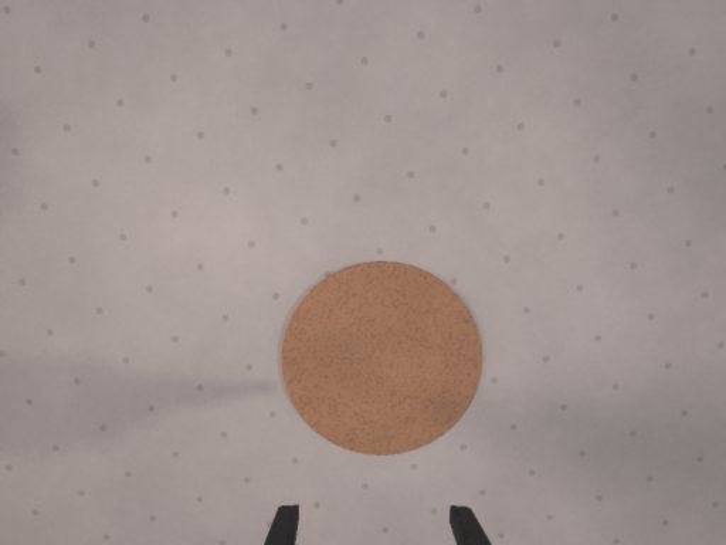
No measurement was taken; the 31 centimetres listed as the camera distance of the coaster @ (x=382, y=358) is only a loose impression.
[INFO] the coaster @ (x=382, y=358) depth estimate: 22.8 centimetres
